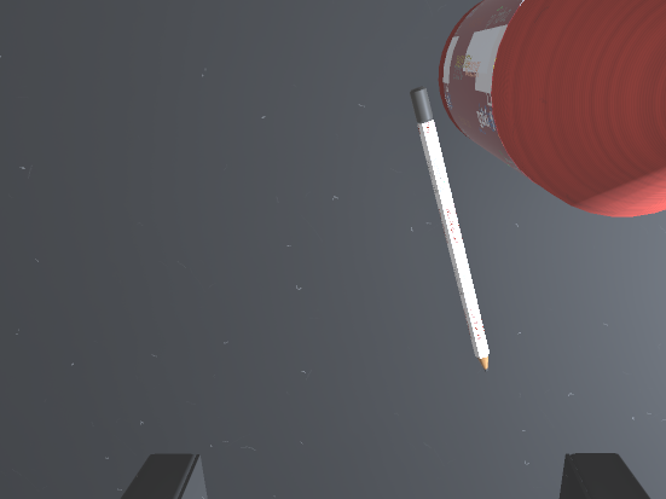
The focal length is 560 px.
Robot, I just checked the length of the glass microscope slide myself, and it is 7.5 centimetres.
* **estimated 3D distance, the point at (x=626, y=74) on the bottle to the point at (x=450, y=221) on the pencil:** 15.6 centimetres
